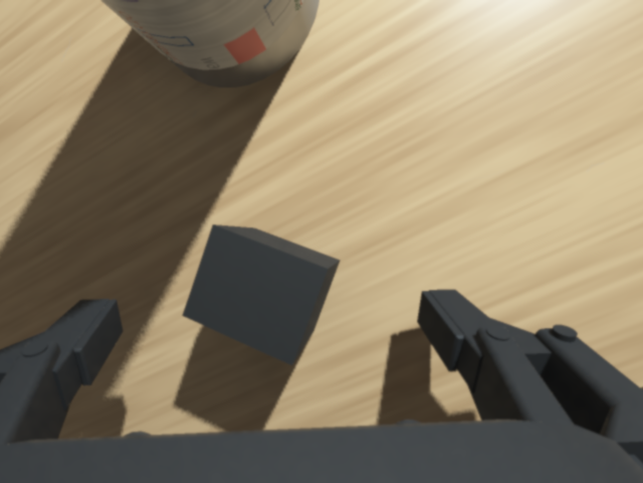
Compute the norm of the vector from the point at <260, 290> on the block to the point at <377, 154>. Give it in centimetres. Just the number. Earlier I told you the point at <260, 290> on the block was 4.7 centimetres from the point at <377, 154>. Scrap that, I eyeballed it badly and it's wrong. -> 6.1
